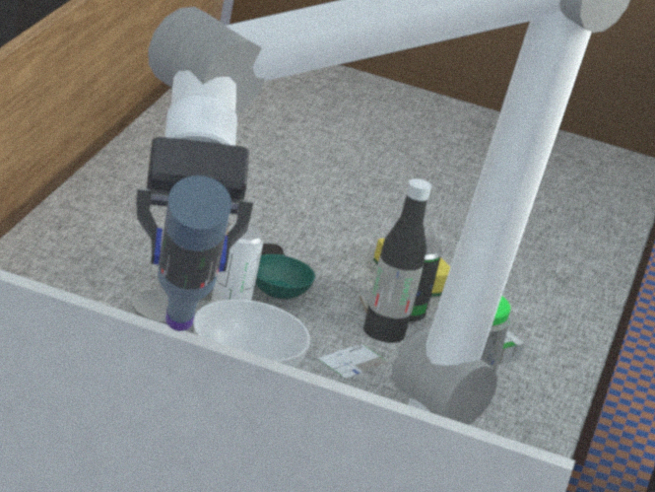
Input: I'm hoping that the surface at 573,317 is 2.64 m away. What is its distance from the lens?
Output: 2.69 m
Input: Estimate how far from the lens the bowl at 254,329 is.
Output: 2.43 m
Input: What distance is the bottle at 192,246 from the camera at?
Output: 1.74 m
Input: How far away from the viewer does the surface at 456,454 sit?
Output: 1.92 m
